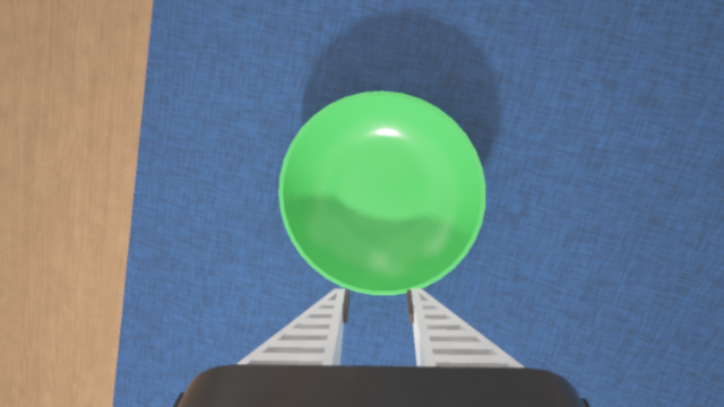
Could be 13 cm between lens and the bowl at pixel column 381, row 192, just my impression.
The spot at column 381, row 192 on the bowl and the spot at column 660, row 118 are 19.9 cm apart.
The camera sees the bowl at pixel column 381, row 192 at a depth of 29.2 cm.
